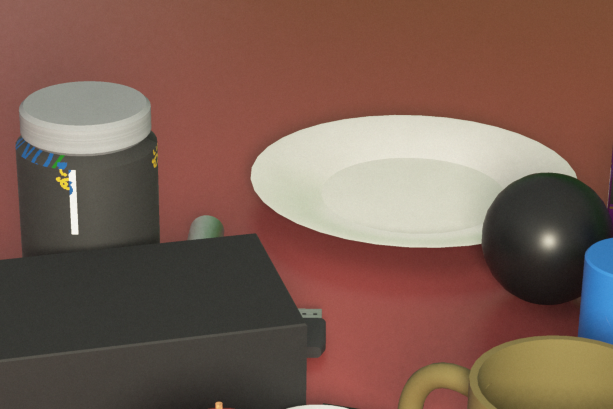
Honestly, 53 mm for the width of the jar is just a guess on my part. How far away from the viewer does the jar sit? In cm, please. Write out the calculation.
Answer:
Actual size: about 6.5 cm
Edge pixels: (17, 171), (157, 162)
Size in the image = sqrt((157 - 17)^2 + (171 - 162)^2) = 140 px
Focal length: about 1740 px
Depth = focal length * actual size / size in the image = 1740 * 6.5 / 140 = 80.8 cm
